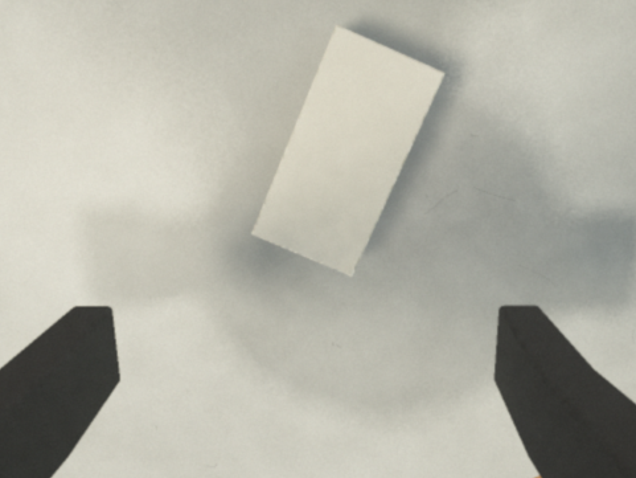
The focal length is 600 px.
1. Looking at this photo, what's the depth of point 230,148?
approximately 18.7 cm
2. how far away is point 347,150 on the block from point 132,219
approximately 7.6 cm
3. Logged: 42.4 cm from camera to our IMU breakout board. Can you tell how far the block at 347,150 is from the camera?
approximately 16.8 cm
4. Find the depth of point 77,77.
approximately 18.5 cm
